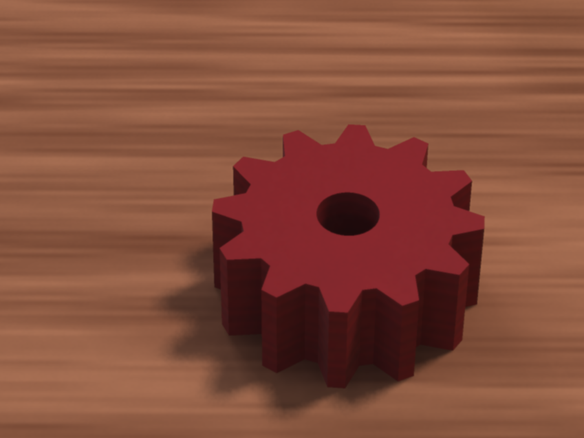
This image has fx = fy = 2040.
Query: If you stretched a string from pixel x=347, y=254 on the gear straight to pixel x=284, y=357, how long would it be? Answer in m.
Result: approximately 0.024 meters
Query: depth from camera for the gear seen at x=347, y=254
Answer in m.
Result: approximately 0.397 meters
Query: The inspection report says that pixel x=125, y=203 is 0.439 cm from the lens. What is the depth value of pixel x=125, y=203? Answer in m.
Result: I think there's been a mix-up: it looks like 0.439 meters, not 0.439 cm.
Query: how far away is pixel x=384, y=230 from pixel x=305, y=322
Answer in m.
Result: approximately 0.024 meters
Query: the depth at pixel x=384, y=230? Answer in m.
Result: approximately 0.402 meters
